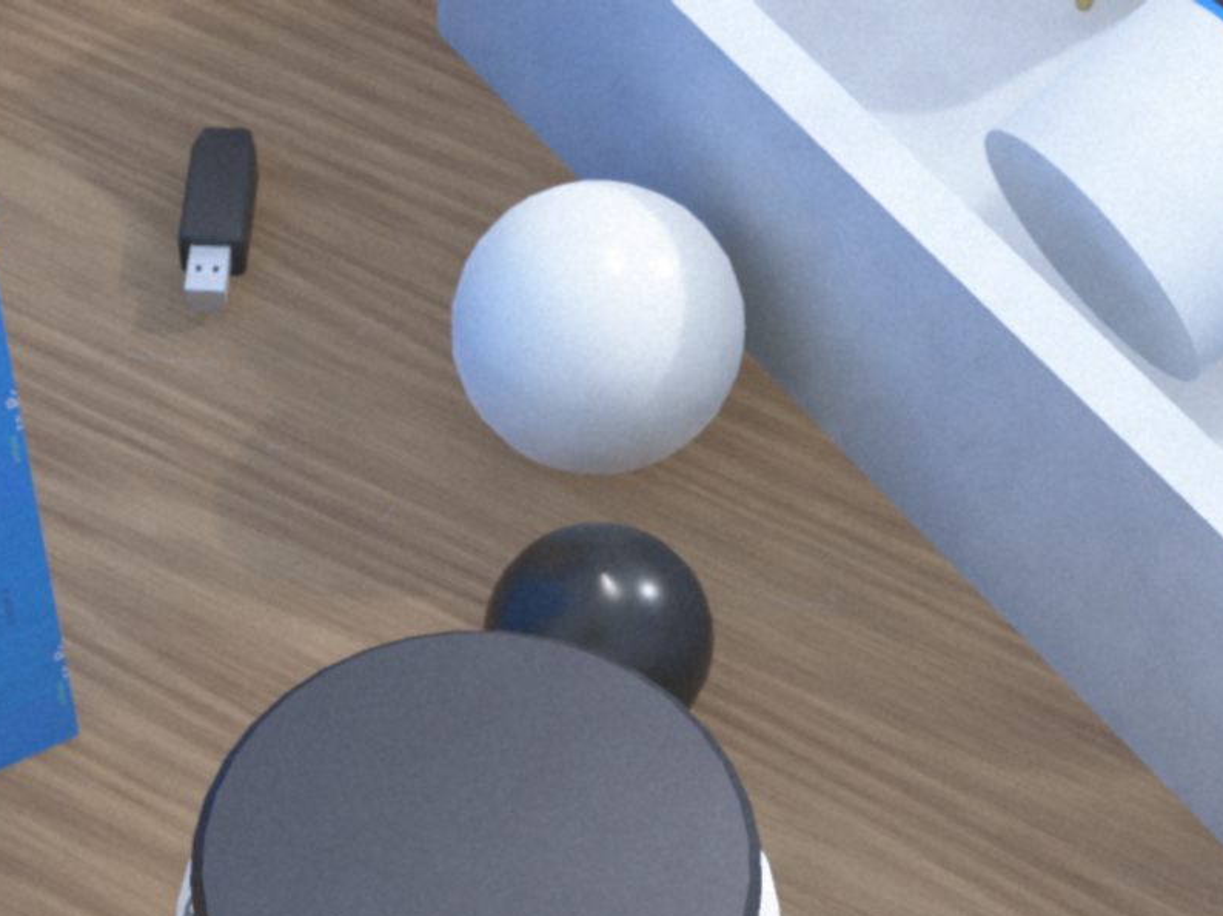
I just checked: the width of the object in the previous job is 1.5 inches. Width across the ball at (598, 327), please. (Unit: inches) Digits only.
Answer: 2.2
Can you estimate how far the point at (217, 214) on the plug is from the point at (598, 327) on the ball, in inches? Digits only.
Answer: 4.2
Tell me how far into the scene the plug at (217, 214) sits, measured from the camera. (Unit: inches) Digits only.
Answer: 28.6
